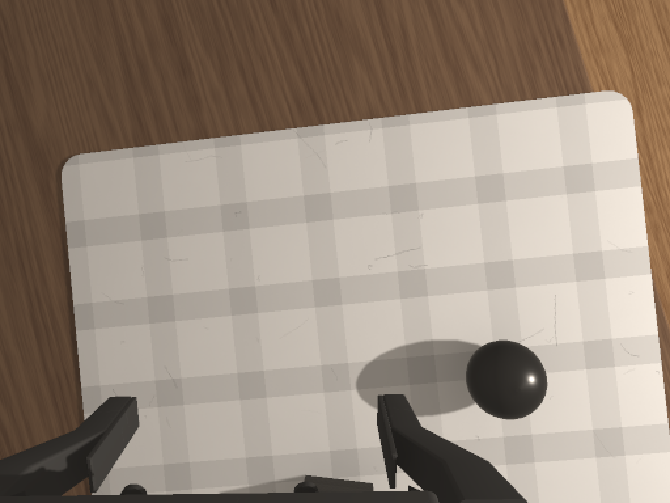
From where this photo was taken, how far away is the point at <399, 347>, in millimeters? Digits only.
238
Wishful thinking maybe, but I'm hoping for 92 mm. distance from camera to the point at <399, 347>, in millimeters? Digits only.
238
